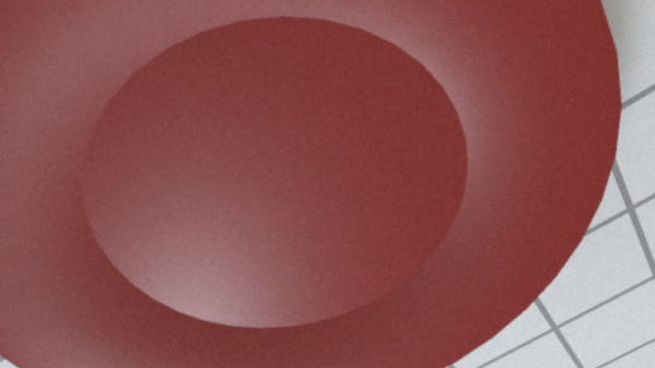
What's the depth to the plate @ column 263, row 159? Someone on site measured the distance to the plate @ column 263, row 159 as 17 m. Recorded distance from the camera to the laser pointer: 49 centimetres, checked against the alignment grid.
About 17 centimetres, going by the photo. Is 17 m a typo?
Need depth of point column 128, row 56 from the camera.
14 centimetres
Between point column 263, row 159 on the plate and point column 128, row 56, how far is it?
5 centimetres
